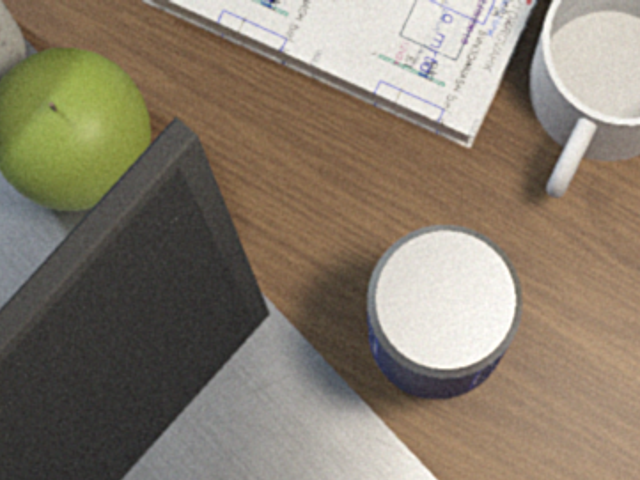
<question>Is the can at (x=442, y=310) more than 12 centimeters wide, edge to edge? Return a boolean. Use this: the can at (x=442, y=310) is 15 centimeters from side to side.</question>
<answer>true</answer>
